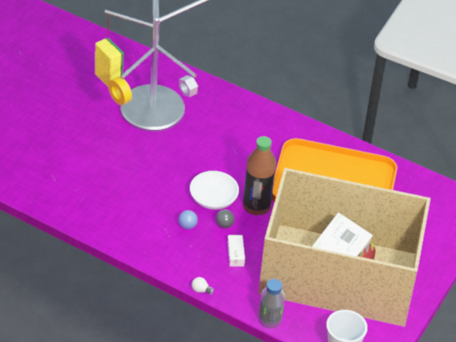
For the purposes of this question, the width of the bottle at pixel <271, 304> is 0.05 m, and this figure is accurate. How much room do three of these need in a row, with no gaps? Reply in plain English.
That comes to 0.15 m.
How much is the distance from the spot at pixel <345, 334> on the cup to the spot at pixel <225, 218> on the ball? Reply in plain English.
I get 0.4 m.
